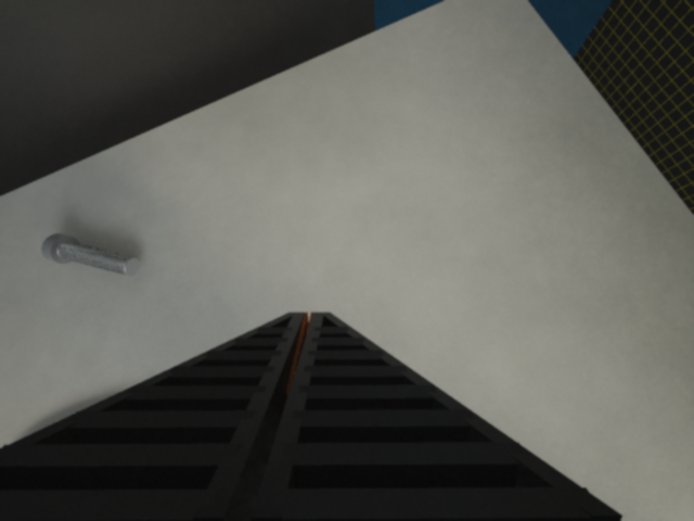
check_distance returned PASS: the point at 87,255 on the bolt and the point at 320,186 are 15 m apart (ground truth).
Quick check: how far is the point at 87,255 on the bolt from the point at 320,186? I think there's been a mix-up: it looks like 15 centimetres, not 15 m.
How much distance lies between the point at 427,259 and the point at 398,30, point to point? approx. 16.9 centimetres
